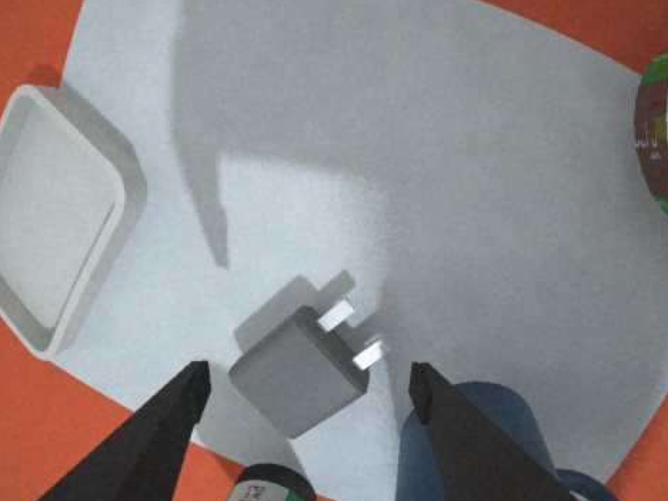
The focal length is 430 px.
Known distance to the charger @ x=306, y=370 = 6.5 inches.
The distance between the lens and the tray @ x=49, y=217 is 7.7 inches.
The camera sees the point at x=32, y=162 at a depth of 7.5 inches.
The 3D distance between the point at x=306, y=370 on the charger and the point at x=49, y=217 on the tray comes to 6.4 inches.
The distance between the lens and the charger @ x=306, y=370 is 6.5 inches.
